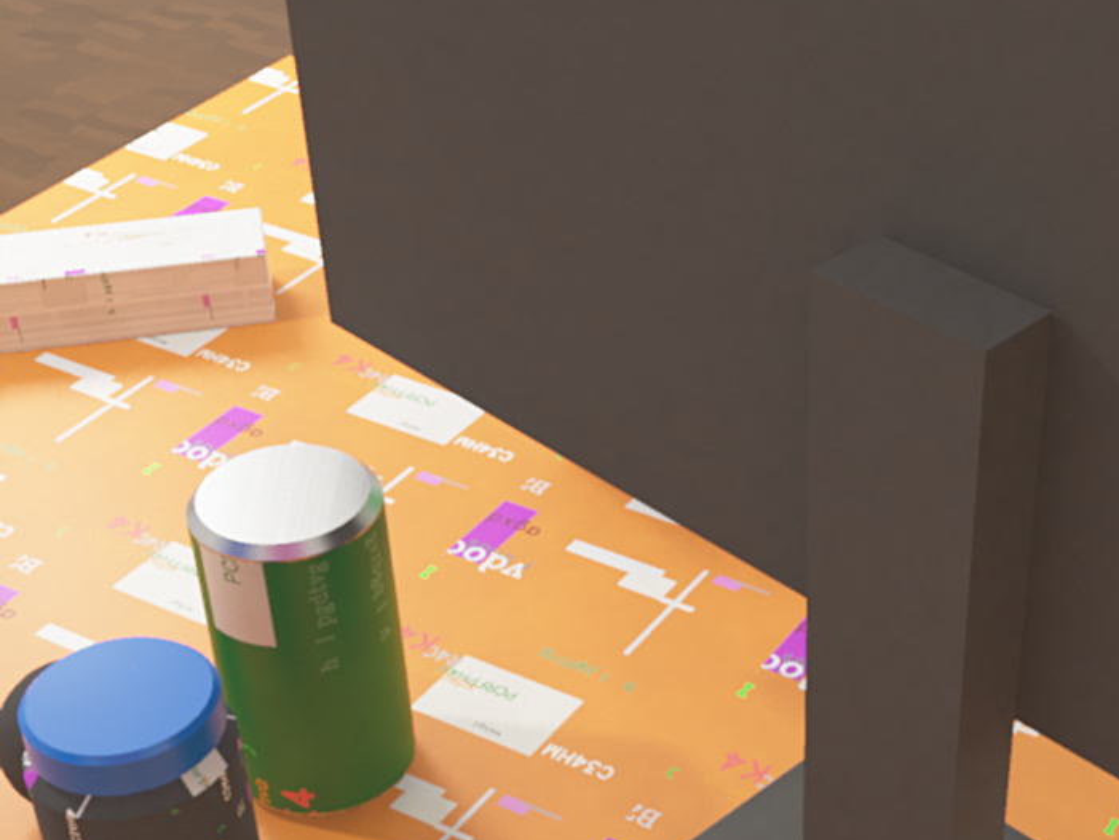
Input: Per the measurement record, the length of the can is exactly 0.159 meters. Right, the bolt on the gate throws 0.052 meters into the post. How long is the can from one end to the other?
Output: 0.159 meters
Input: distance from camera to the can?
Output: 0.864 meters
